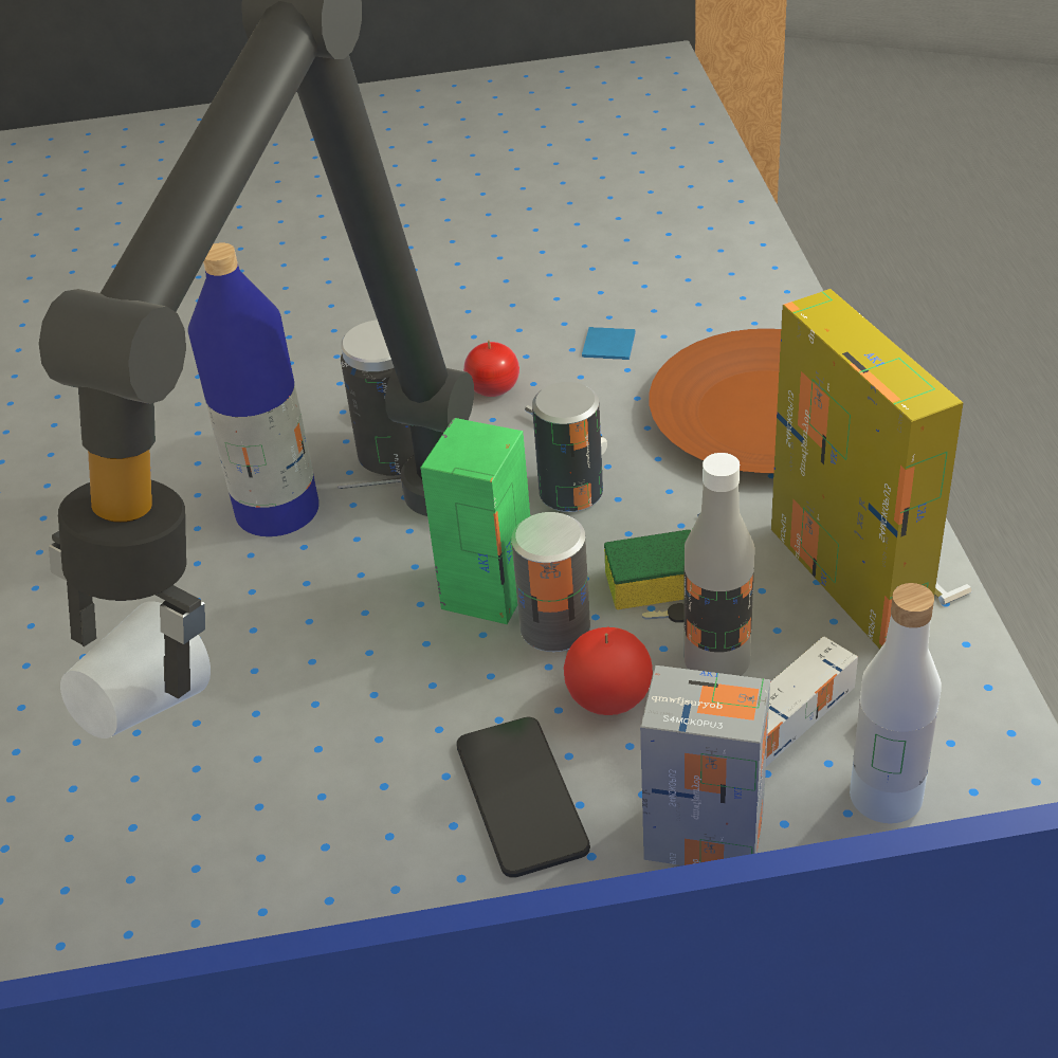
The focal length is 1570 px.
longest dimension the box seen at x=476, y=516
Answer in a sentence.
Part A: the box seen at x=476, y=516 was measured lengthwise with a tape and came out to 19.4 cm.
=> It's 19.4 cm long.
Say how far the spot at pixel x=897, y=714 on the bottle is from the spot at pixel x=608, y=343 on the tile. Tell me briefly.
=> 73.1 cm
